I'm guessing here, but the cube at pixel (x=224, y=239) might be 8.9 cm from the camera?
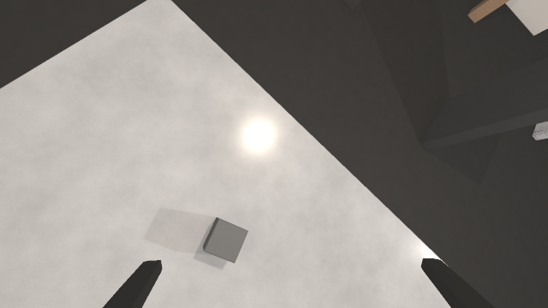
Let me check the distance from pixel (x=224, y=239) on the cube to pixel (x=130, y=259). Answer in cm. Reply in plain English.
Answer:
It's about 9.7 cm.
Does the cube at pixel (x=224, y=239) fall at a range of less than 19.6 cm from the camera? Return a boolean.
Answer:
false
